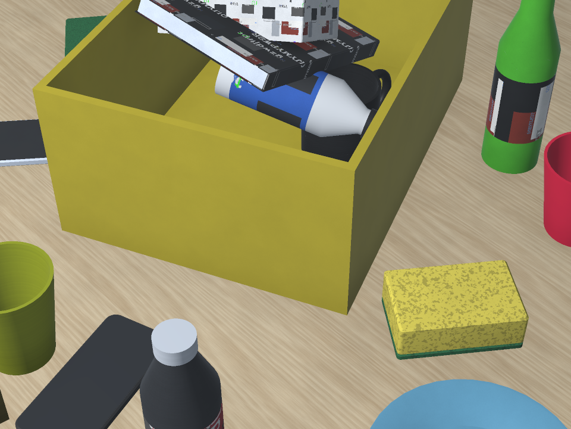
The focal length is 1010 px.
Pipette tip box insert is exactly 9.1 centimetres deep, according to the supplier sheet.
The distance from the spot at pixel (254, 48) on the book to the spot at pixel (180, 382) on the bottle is 36 centimetres.
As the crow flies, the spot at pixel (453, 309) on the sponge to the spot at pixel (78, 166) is 36.3 centimetres.
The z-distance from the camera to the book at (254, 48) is 91.5 centimetres.
